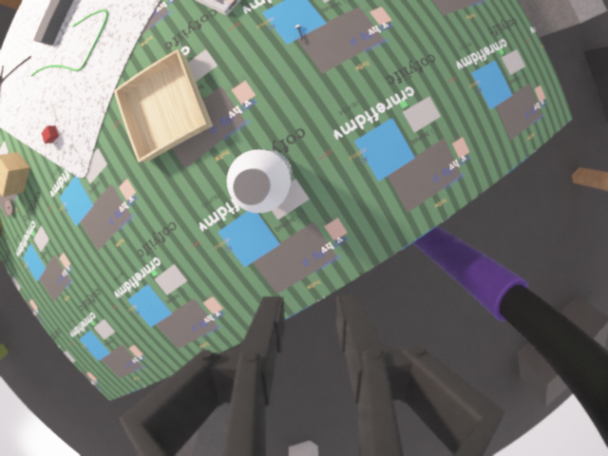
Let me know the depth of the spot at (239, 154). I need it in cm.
34.9 cm

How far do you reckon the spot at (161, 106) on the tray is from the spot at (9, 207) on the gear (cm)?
43.6 cm

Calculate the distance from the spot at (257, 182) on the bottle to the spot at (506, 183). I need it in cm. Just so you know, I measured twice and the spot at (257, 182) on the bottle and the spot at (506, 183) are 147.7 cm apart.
147.7 cm

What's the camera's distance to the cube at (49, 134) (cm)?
30 cm

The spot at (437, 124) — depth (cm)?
34.2 cm

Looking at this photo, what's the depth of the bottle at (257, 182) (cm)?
21.9 cm

